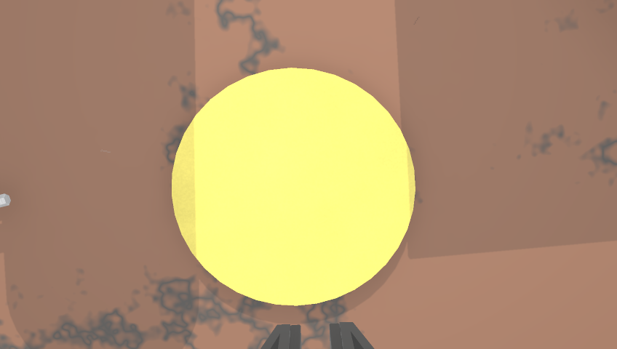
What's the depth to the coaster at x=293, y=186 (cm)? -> Its depth is about 18.7 centimeters.
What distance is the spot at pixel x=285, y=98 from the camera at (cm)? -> Roughly 18.1 centimeters from the viewpoint.
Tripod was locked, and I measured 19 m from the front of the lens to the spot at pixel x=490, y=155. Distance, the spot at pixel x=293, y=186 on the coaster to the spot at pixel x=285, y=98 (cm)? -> Looks like 3.1 centimeters.
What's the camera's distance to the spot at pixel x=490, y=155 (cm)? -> I think there's been a mix-up: it looks like 19 centimeters, not 19 m.
